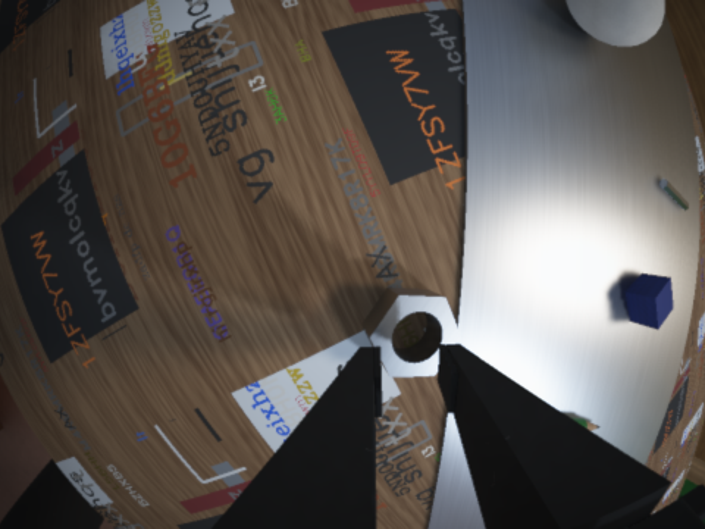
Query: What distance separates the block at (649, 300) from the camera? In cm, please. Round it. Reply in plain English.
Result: Seen from the camera, the block at (649, 300) lies at a depth of 14 cm.
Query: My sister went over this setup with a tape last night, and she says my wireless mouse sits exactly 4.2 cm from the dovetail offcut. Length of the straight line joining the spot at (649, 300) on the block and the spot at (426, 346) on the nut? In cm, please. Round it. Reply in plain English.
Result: The segment joining the spot at (649, 300) on the block and the spot at (426, 346) on the nut has a length of 15 cm.
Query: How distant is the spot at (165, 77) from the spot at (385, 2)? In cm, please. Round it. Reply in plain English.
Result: The vector from the spot at (385, 2) to the spot at (165, 77) has a length of 10 cm.
